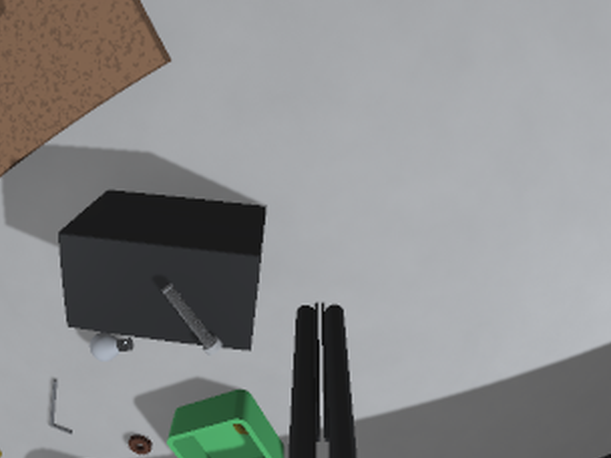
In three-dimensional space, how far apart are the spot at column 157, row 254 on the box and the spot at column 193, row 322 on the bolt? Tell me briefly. My estimate is 4.8 centimeters.
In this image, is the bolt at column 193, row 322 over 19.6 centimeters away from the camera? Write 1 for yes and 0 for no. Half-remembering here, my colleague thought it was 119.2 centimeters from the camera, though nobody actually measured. 1
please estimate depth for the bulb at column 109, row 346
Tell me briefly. 39.3 centimeters.
